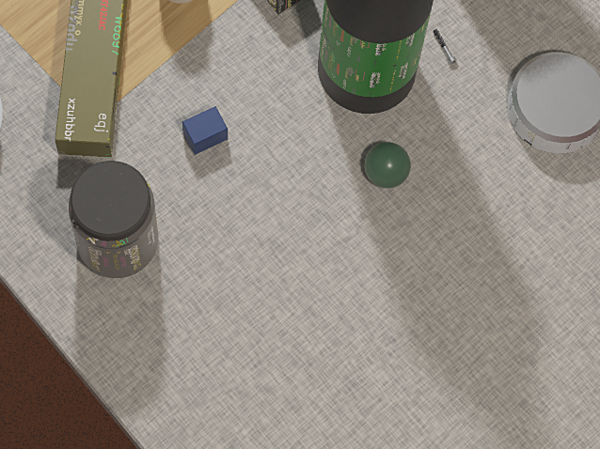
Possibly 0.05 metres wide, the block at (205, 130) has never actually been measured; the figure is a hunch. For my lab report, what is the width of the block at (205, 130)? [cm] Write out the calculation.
Depth ≈ 158.1 cm
Opposite edges: (186, 139), (223, 121)
Span in pixels = √((223 − 186)² + (139 − 121)²) = 41 px
Focal length ≈ 1830 px
Physical span = depth × span in pixels / focal length = 158.1 × 41 / 1830 = 3.5 cm
